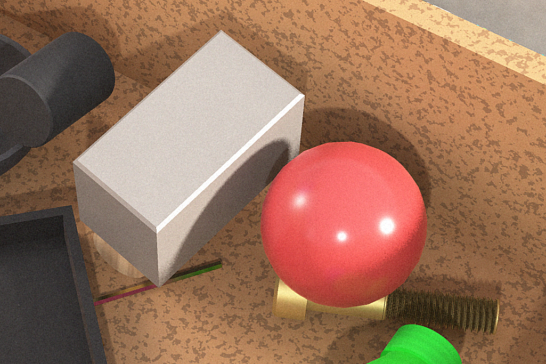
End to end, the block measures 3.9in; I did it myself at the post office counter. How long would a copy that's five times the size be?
19.5in
